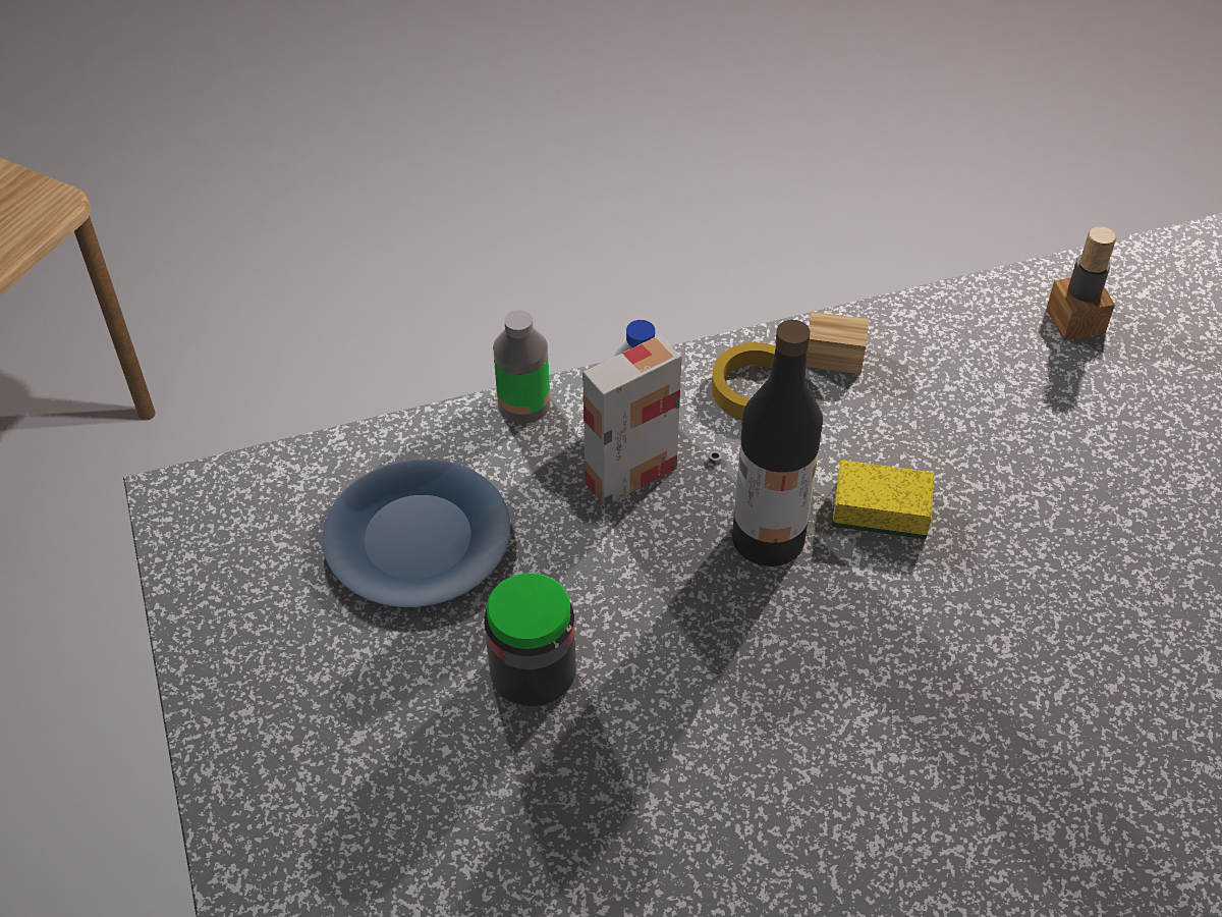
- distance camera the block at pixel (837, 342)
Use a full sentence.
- The z-distance from the camera to the block at pixel (837, 342) is 174 cm.
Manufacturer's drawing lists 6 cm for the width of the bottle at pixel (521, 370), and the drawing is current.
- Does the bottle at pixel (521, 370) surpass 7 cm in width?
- No
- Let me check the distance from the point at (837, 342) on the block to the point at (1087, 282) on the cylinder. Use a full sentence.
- The Euclidean distance from the point at (837, 342) on the block to the point at (1087, 282) on the cylinder measures 31 cm.
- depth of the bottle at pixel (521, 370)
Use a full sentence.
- The camera sees the bottle at pixel (521, 370) at a depth of 175 cm.
